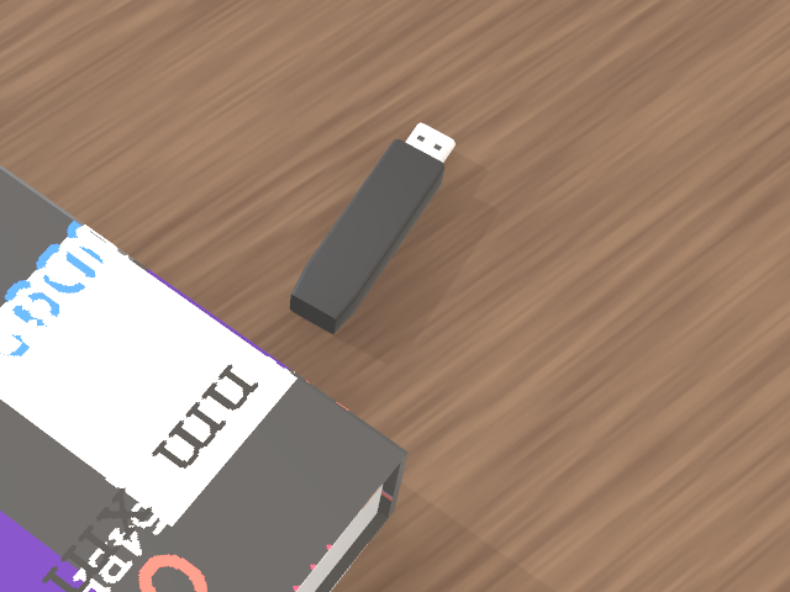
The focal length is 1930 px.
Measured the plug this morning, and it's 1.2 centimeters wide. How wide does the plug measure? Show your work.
Real span = 1.2 cm, as given
There's nothing to calculate: the width is 1.2 cm.
